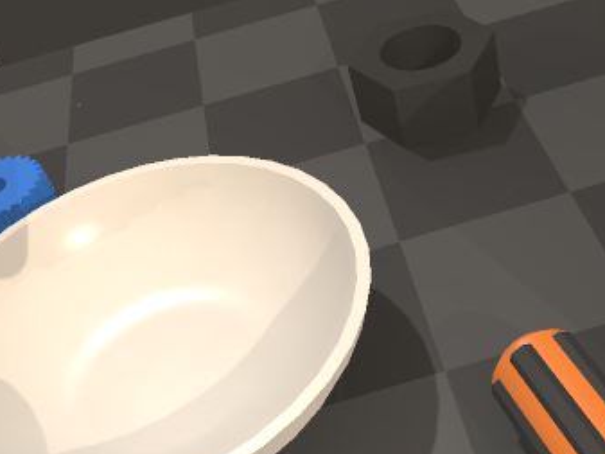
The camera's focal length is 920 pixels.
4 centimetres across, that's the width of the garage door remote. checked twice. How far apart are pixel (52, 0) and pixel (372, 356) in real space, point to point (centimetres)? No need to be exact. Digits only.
46
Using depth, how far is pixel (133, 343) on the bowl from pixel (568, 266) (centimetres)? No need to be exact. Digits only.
11
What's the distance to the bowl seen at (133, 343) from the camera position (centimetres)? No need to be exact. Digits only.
23
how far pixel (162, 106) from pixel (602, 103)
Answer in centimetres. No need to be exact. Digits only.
15
